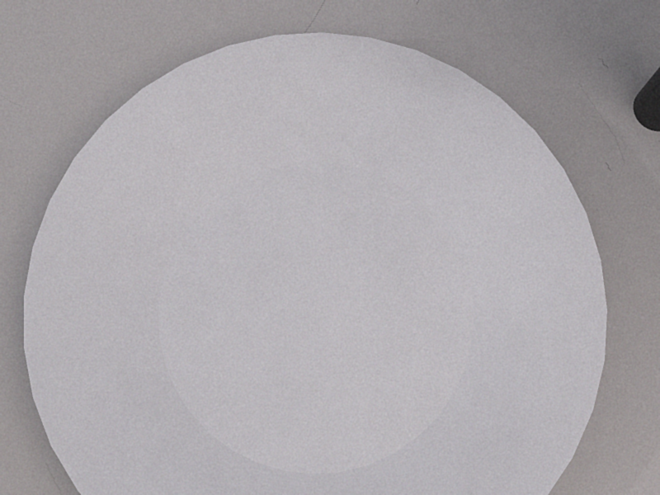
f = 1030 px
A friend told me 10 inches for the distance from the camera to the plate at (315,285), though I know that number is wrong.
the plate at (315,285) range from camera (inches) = 15
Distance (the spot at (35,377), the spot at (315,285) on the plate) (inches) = 4
